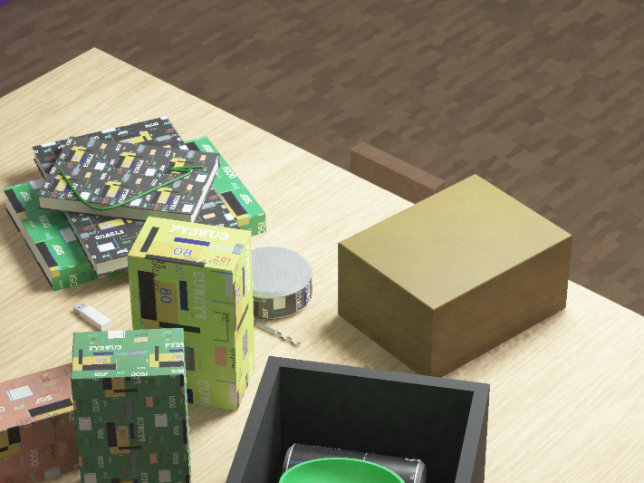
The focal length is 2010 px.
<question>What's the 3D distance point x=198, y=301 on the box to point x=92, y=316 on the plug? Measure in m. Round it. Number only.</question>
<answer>0.2</answer>
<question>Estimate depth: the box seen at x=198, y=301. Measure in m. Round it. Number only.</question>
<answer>1.9</answer>
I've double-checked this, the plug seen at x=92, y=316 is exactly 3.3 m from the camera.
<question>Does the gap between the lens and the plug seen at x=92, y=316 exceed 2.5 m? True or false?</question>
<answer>True.</answer>
